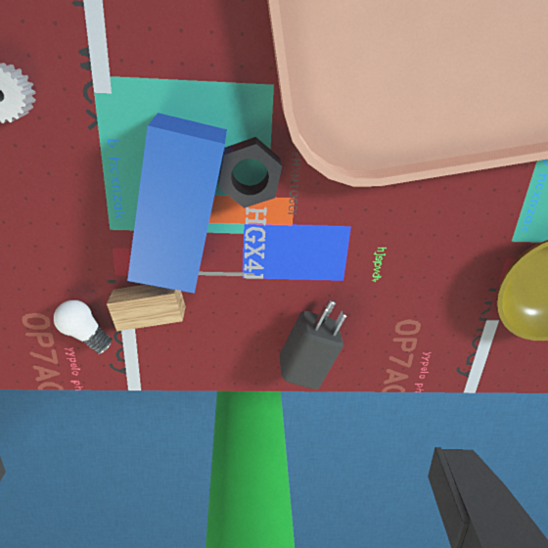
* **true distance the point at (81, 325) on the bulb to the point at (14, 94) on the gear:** 14 centimeters
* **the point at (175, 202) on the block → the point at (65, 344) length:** 15 centimeters
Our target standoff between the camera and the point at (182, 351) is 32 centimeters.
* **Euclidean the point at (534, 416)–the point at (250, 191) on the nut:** 179 centimeters
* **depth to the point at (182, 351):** 35 centimeters
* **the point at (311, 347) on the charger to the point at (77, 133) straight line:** 19 centimeters
